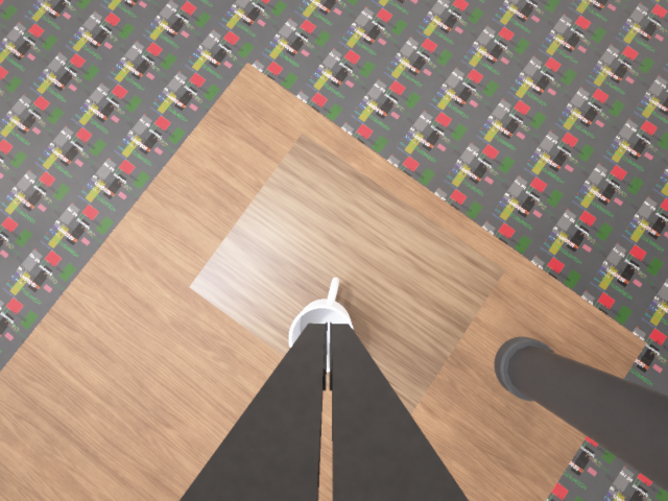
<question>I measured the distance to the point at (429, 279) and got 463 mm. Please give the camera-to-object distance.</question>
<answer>463 mm.</answer>
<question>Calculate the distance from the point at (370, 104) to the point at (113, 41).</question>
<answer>Around 1357 mm.</answer>
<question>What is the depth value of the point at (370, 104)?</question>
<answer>Around 1460 mm.</answer>
